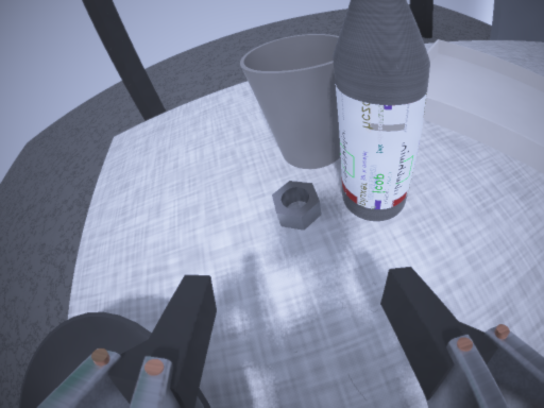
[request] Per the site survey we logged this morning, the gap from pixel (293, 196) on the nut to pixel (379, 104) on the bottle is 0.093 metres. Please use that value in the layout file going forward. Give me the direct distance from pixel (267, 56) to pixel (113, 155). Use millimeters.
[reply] 237 mm
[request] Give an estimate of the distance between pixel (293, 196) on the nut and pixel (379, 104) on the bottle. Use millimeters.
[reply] 93 mm
